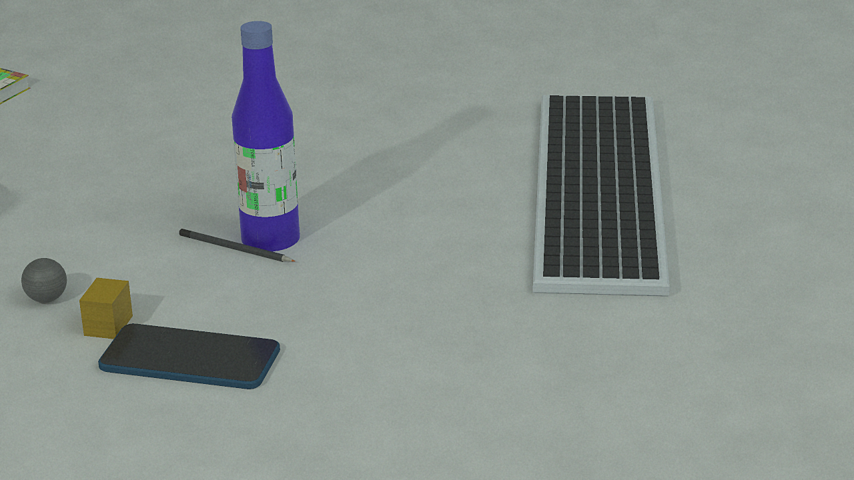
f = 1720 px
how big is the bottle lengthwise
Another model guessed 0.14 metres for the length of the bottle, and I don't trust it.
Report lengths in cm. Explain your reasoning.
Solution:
Depth ≈ 169.4 cm
Edge pixels: (256, 21), (270, 251)
Apparent size = √((270 − 256)² + (251 − 21)²) = 230 px
Physical size = depth × apparent size / focal length = 169.4 × 230 / 1720 = 22.7 cm
